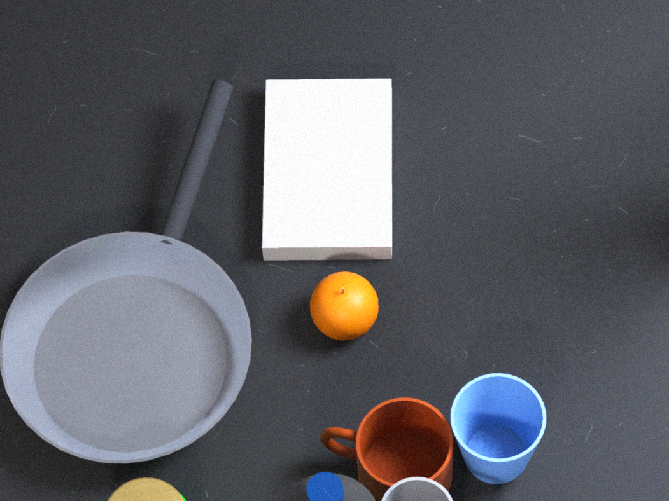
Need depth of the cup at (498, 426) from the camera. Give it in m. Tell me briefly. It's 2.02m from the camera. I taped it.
2.02m, going by the figure you gave.
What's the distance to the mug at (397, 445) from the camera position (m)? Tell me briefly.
Depth: 2.02m.
